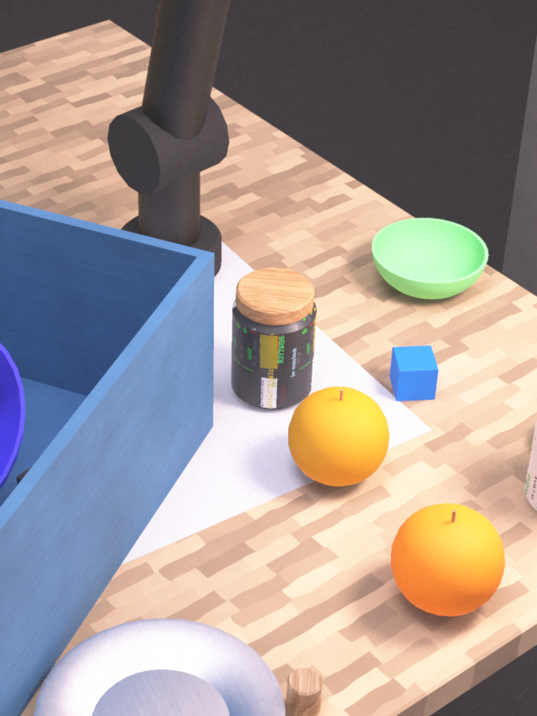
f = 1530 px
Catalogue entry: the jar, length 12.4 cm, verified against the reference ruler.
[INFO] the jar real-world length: 12.4 cm
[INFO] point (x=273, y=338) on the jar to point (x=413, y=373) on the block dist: 13.8 cm
